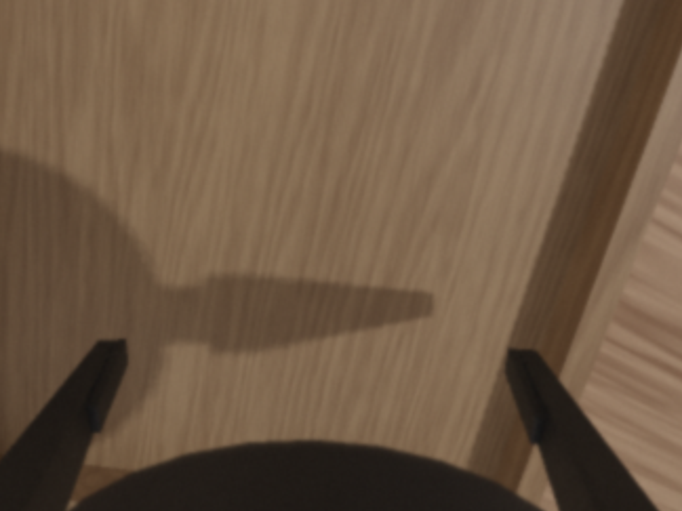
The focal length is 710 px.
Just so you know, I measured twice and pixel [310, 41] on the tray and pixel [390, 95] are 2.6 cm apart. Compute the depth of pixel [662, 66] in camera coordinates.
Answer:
18.1 cm
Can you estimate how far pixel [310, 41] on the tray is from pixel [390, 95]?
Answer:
2.6 cm
